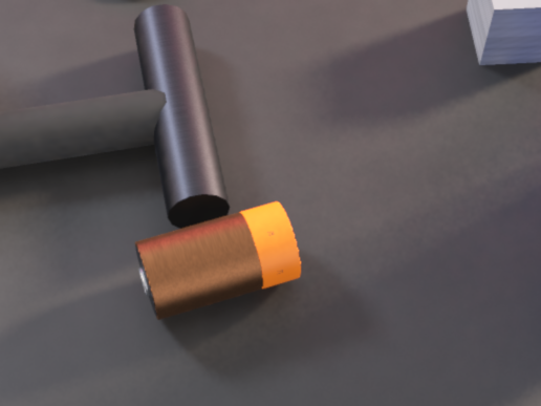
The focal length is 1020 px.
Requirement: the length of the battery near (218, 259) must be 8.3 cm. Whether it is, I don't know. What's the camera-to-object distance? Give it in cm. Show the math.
Real size ≈ 6.3 cm
Edges: (143, 281), (295, 238)
Apparent size = √((295 - 143)² + (281 - 238)²) = 158 px
Depth = focal length · real size / apparent size = 1020 · 6.3 / 158 = 40.7 cm
